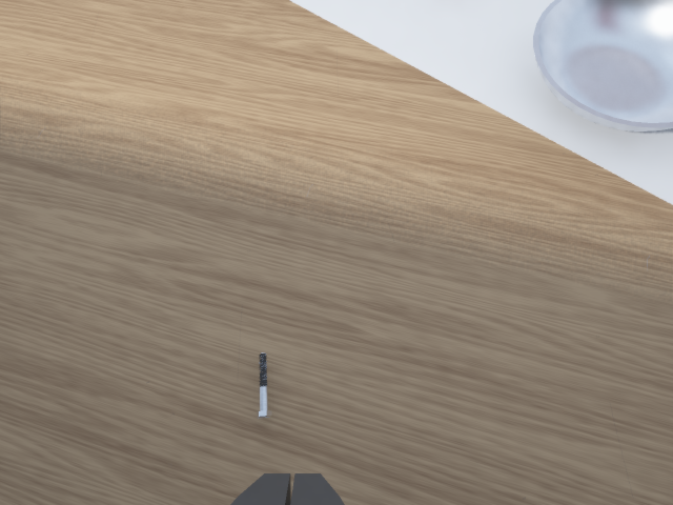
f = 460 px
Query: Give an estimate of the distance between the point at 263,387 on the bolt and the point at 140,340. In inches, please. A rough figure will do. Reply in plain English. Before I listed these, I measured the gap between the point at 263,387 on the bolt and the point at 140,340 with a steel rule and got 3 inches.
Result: 3 inches
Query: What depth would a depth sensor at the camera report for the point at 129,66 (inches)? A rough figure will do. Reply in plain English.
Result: It's 13 inches away.
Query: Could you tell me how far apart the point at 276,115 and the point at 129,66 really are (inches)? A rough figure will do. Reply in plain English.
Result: I get 5 inches.
